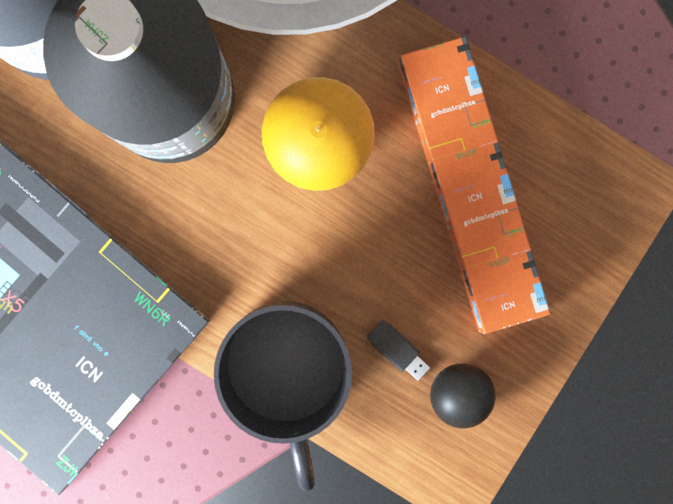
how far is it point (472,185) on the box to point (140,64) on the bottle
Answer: 12.2 in
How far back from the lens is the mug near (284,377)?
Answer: 39.4 in
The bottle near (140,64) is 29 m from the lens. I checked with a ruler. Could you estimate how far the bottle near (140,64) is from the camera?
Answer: 29 m can't be right. It looks like about 28.6 in.
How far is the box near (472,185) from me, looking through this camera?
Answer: 38.2 in
